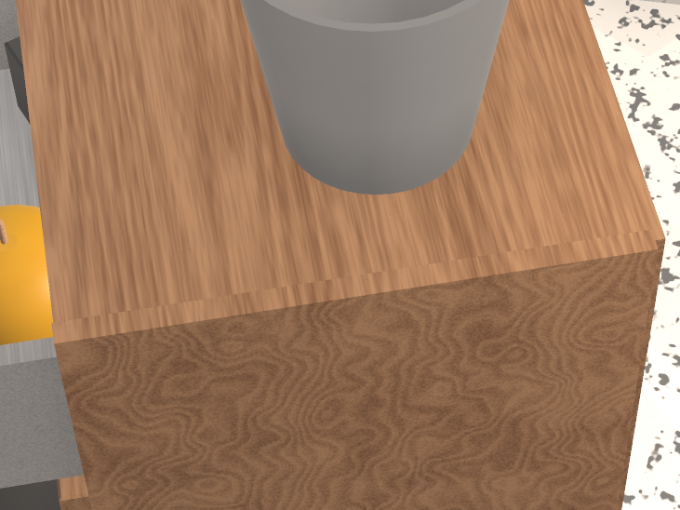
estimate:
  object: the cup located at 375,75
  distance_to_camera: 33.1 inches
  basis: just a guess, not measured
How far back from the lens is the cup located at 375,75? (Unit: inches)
24
